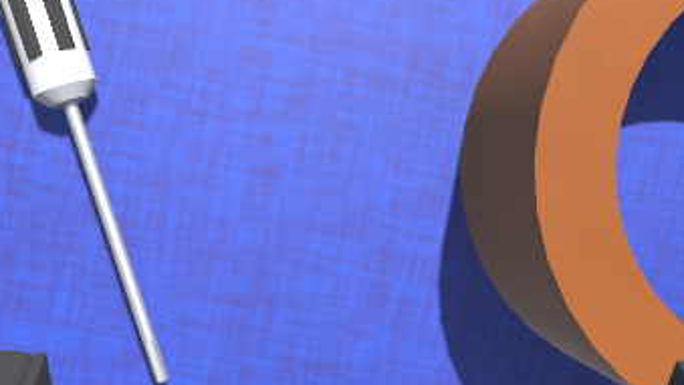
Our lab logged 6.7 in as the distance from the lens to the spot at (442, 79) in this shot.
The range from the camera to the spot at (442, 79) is 6.7 in.
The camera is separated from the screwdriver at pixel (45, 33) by 5.8 in.
